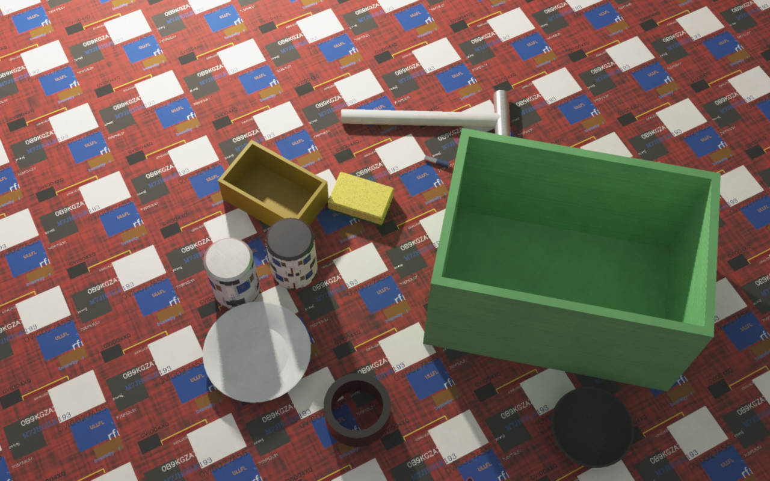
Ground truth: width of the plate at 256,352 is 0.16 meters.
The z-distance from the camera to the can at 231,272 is 1.39 meters.
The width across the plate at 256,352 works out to 0.16 meters.
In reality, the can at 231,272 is 0.07 meters wide.
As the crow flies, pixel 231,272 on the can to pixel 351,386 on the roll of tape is 0.24 meters.
